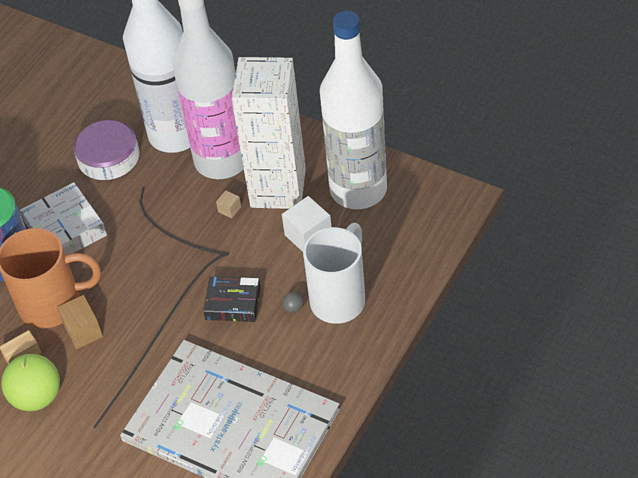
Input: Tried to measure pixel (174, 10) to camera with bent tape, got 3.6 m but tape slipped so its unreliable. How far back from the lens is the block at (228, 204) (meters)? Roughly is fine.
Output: The camera is 1.8 m from the block at (228, 204).
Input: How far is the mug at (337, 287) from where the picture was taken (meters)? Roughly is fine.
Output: Approximately 1.6 m.
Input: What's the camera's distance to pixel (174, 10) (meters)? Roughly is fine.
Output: Close to 3.3 m.
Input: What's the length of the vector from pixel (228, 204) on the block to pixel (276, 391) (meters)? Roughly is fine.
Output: They're about 0.3 m apart.
